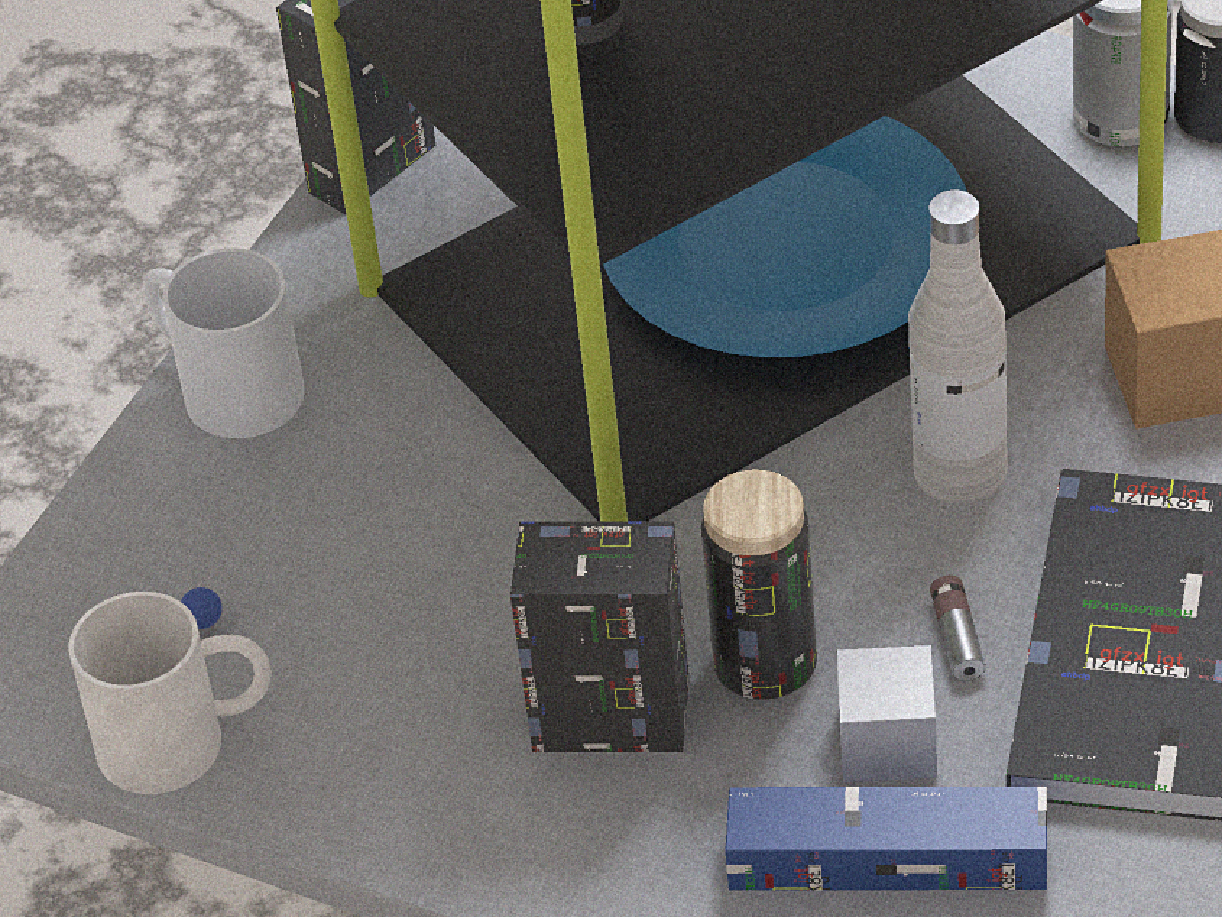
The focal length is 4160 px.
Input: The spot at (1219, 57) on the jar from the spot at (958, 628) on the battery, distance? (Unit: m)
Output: ~0.49 metres
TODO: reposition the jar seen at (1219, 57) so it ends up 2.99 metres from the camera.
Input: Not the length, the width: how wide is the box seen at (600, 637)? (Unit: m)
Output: ~0.1 metres
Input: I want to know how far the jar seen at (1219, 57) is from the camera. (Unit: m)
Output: ~2.82 metres
